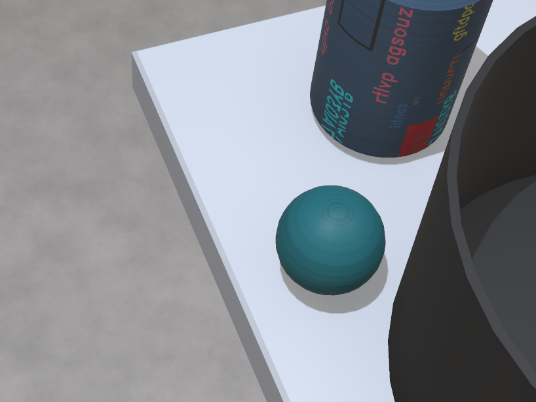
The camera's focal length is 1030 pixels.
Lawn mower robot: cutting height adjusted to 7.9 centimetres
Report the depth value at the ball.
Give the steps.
Real span ≈ 4.2 cm
Opposite edges: (291, 278), (369, 201)
Apparent span = sqrt((369 - 291)^2 + (278 - 201)^2) = 110 px
Distance = focal length * real span / apparent span = 1030 * 4.2 / 110 = 39.3 cm
